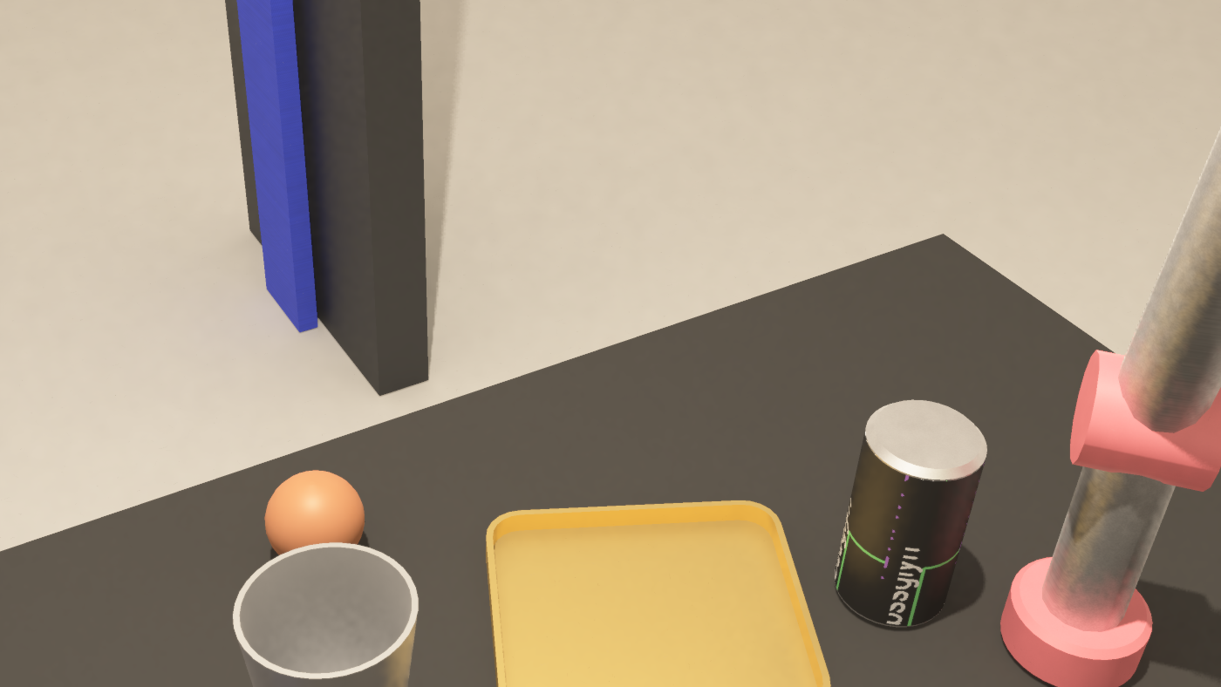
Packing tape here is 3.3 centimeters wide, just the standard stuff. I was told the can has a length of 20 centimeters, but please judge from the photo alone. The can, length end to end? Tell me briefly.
13.3 centimeters end to end.
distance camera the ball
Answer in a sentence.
I'd say 81 centimeters.
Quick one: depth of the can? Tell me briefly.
77.7 centimeters from the camera.
